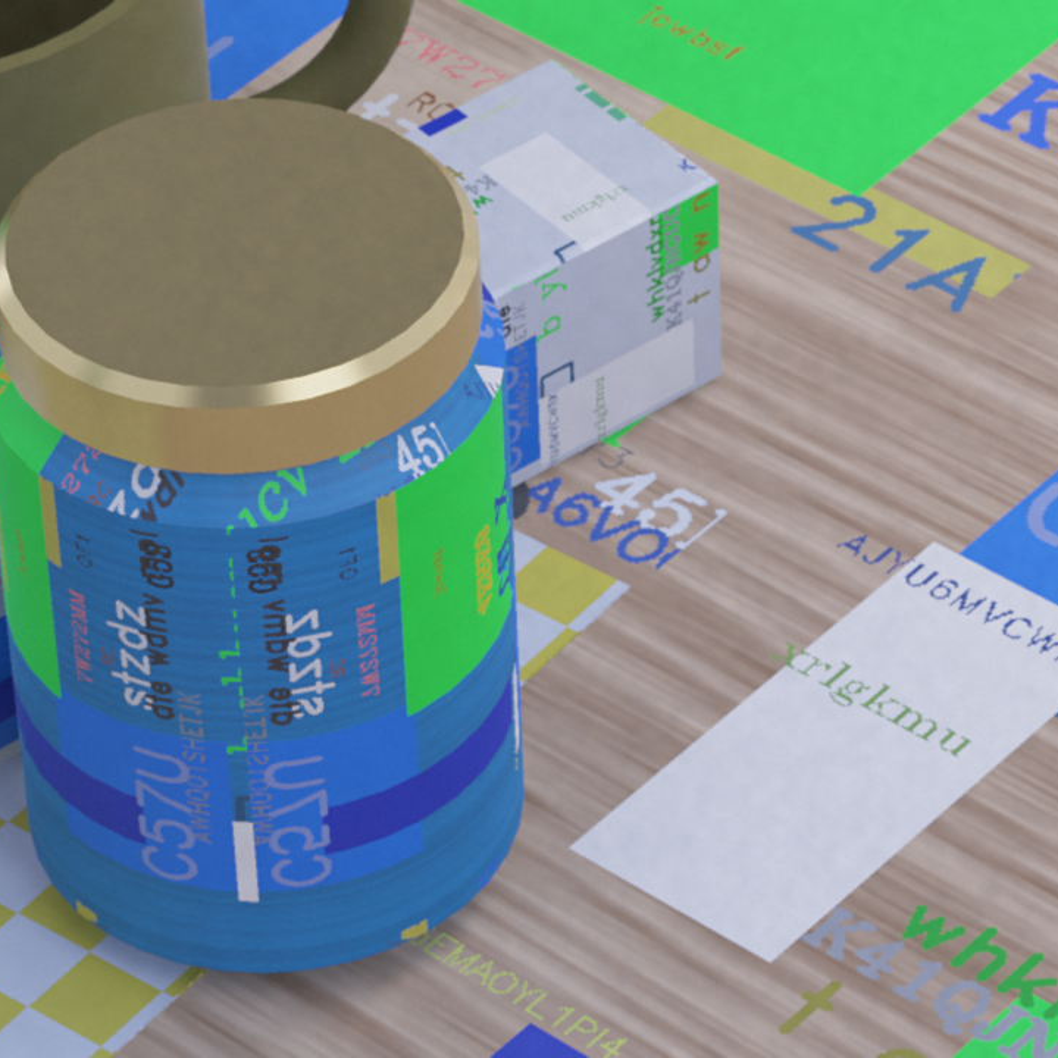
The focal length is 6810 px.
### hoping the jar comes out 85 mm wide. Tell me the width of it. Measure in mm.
69 mm.

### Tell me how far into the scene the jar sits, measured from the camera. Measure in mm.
885 mm.

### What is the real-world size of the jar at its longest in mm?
120 mm.

